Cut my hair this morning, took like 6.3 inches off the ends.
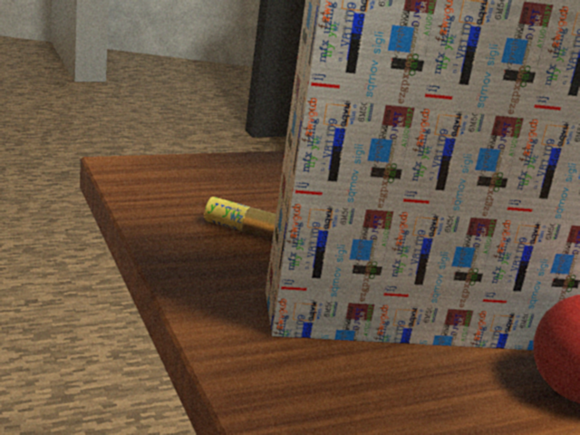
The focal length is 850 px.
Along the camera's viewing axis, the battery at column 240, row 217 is 23.7 inches out.
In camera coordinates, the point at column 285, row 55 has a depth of 123.4 inches.
